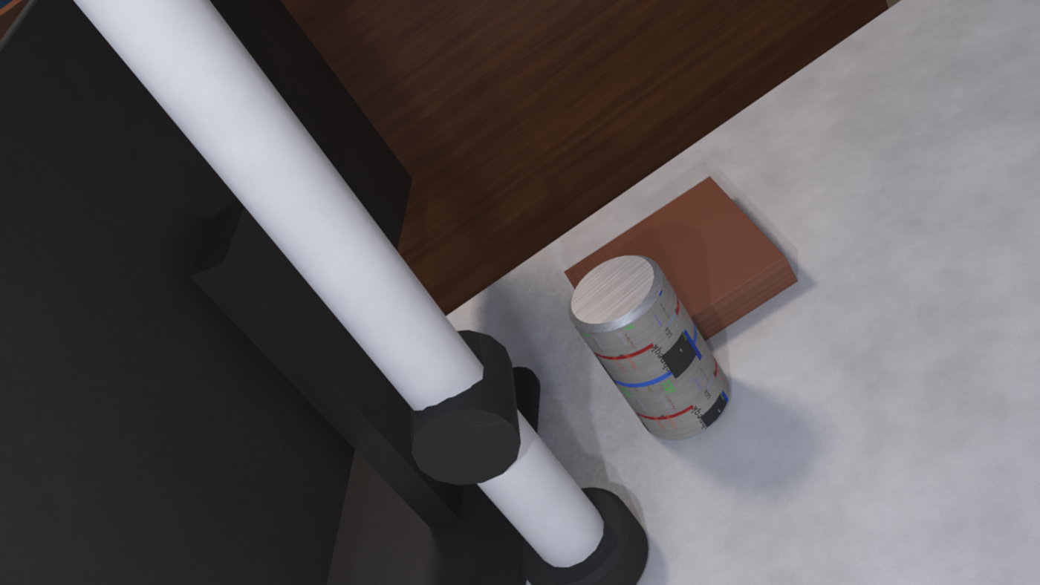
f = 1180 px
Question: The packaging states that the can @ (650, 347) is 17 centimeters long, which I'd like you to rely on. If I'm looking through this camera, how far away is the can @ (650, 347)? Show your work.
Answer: True size: about 17.0 cm (your figure)
Opposite edges: (598, 265), (699, 432)
Size in the image = sqrt((699 - 598)^2 + (432 - 265)^2) = 195 px
Depth = focal length * true size / size in the image = 1180 * 17.0 / 195 = 102.9 cm
